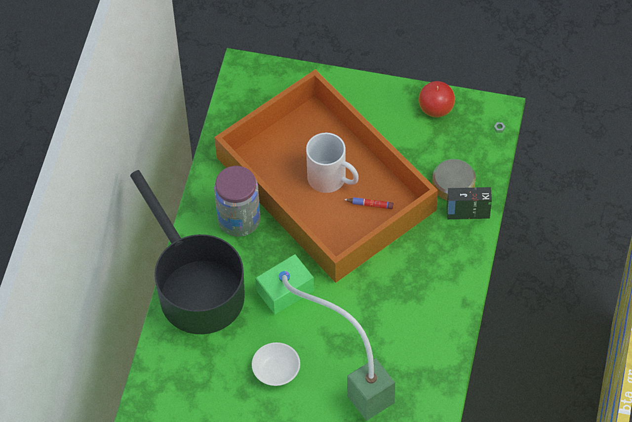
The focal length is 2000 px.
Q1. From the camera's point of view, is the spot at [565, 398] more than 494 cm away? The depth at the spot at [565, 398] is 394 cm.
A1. no

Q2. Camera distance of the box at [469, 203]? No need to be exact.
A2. The camera is 326 cm from the box at [469, 203].

